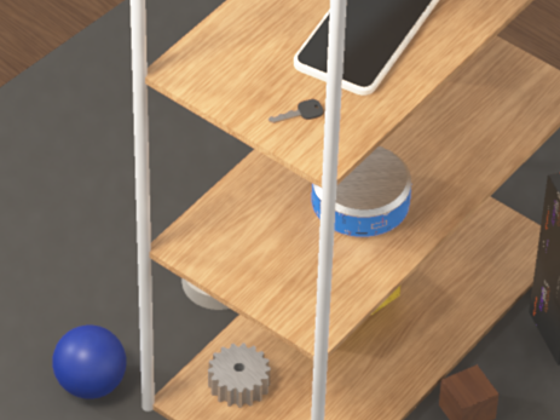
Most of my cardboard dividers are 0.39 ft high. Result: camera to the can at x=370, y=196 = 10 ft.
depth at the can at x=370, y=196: 10 ft.
